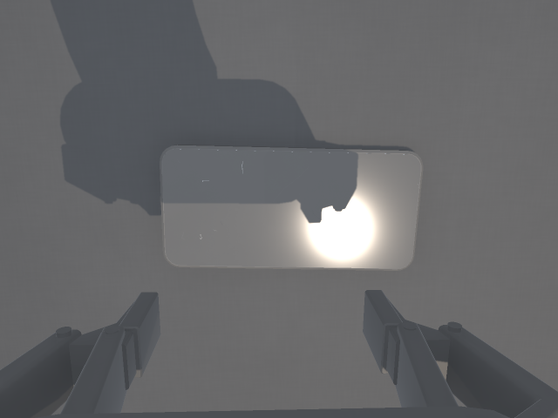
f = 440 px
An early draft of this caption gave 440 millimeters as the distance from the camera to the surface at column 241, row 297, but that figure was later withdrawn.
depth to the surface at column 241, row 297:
275 millimeters
